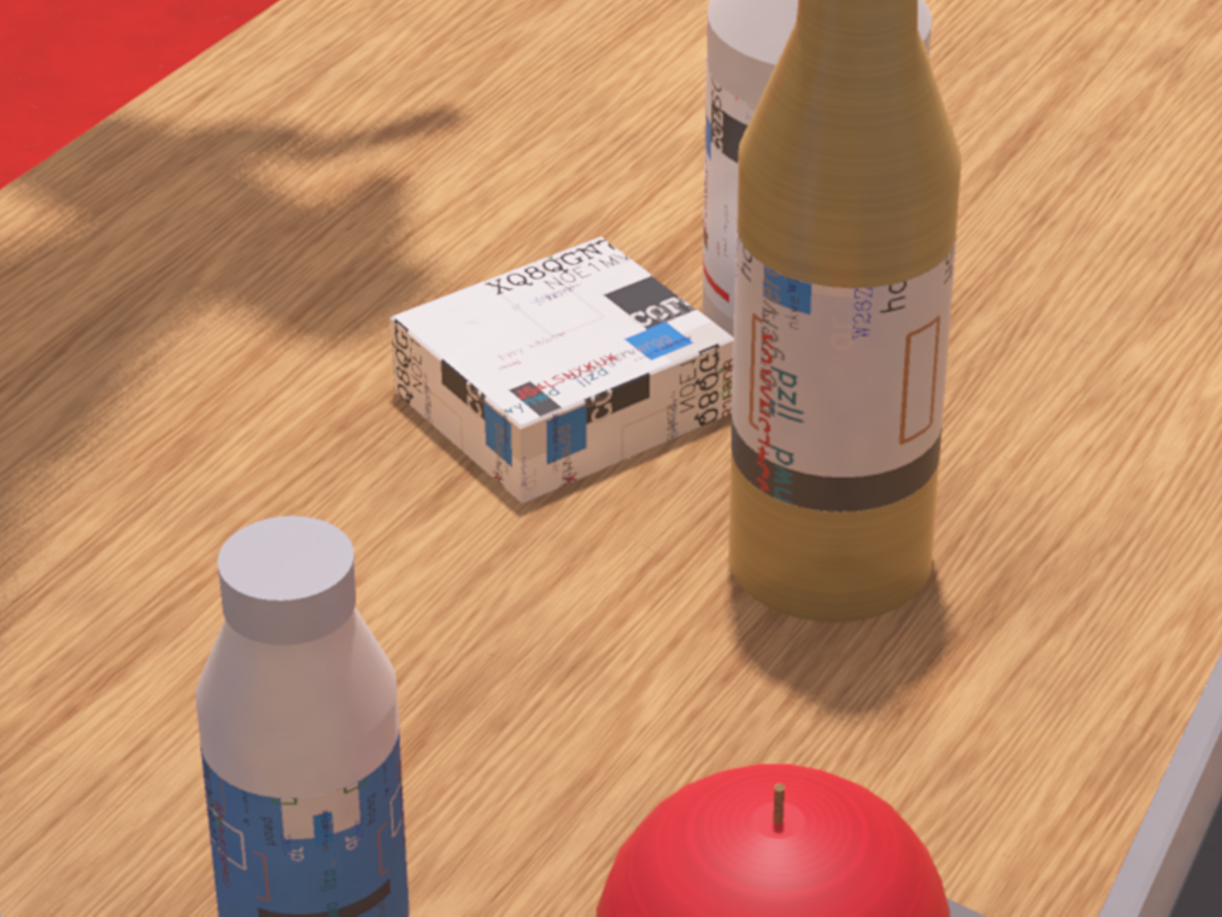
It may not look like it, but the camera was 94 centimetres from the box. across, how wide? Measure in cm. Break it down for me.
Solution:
Distance from the camera ≈ 94.0 cm, as given
Edge pixels: (429, 420), (703, 315)
Size in pixels = √((703 - 429)² + (420 - 315)²) = 293 px
Focal length ≈ 3050 px
True size = distance from the camera · size in pixels / focal length = 94.0 · 293 / 3050 = 9.0 cm
